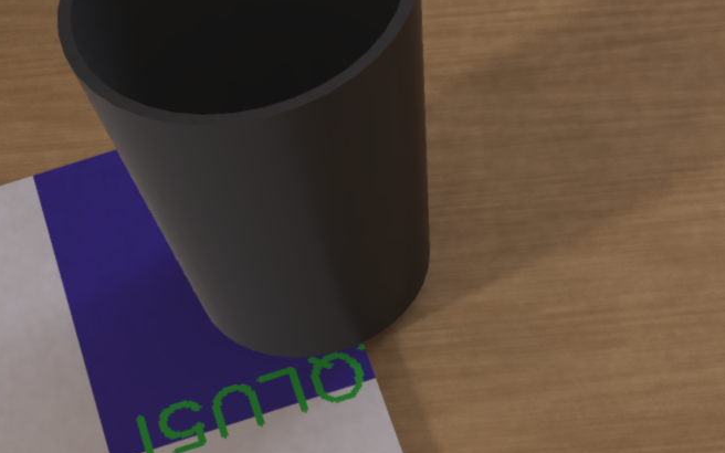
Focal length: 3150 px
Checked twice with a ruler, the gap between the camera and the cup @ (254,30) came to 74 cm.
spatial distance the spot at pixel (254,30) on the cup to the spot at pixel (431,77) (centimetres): 7
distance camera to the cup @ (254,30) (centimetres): 74
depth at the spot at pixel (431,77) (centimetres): 79.4
